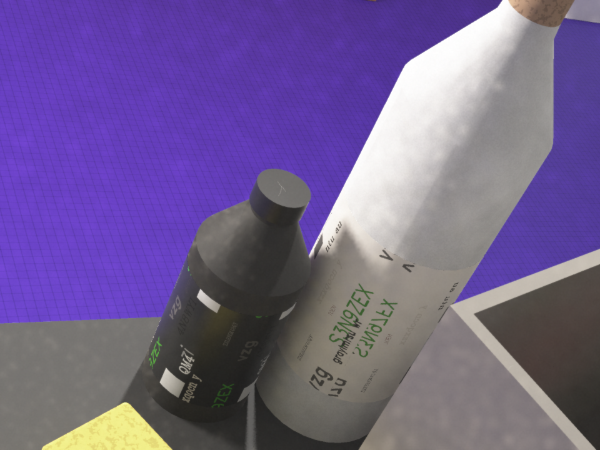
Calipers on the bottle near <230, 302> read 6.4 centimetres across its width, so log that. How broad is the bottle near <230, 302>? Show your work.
Actual size = 6.4 cm, as given
So the width is 6.4 cm.
